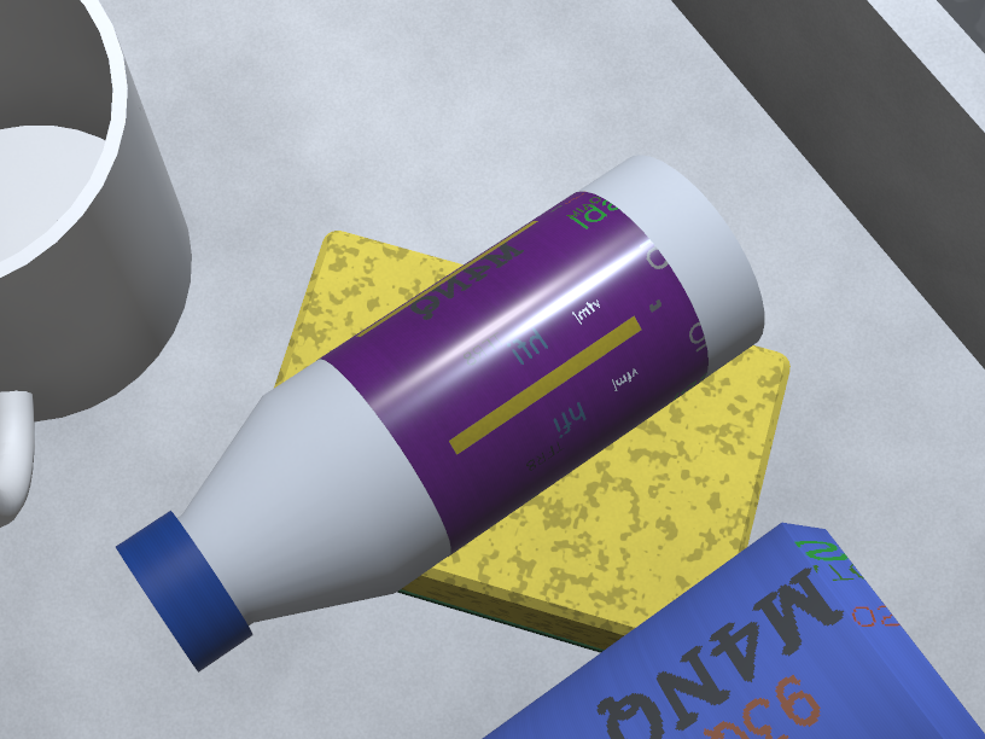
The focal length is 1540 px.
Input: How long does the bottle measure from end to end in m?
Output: about 0.135 m
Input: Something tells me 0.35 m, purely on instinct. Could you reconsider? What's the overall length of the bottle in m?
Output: about 0.135 m
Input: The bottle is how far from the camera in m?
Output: about 0.296 m
